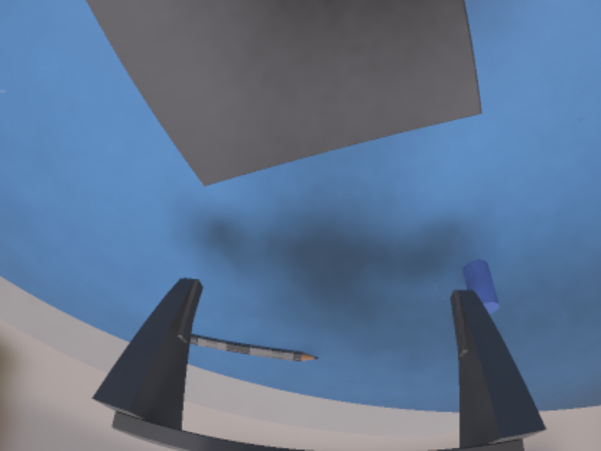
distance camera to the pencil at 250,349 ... 290 millimeters
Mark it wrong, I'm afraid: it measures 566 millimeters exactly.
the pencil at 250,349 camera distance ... 566 millimeters
